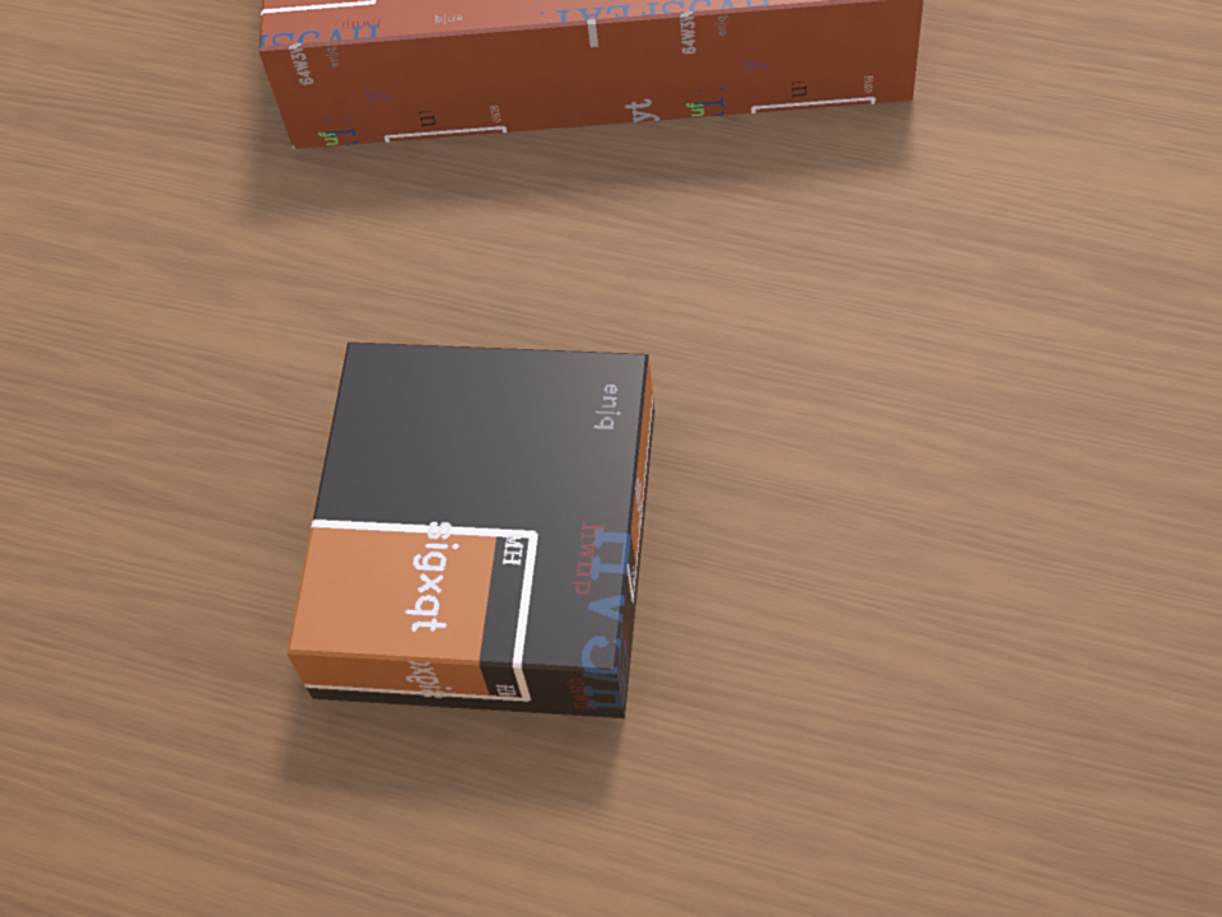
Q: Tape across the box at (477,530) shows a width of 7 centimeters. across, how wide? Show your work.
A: True size ≈ 7.0 cm (from the question)
No estimate is needed, so the answer is 7.0 cm.
